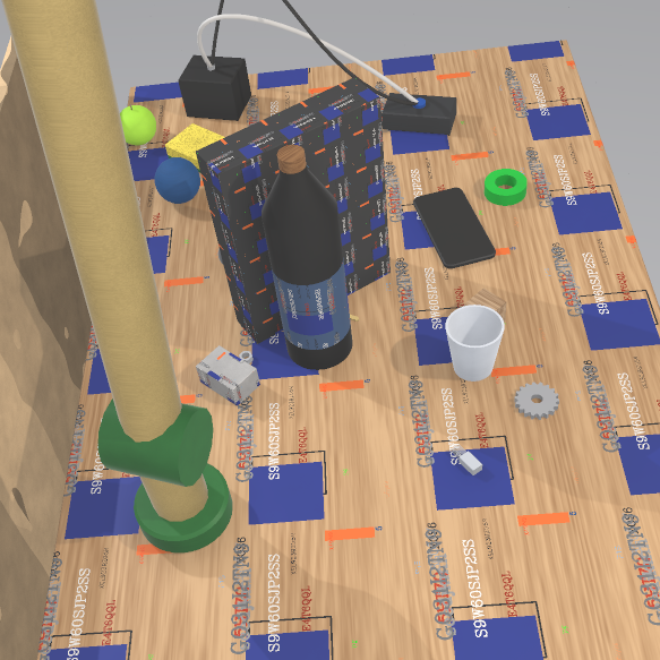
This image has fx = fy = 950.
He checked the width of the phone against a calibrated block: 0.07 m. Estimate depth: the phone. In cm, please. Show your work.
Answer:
Physical size ≈ 7.0 cm (from the question)
Edges: (430, 239), (476, 216)
Size in pixels = √((476 - 430)² + (239 - 216)²) = 51 px
Depth = focal length × physical size / size in pixels = 950 × 7.0 / 51 = 130.4 cm
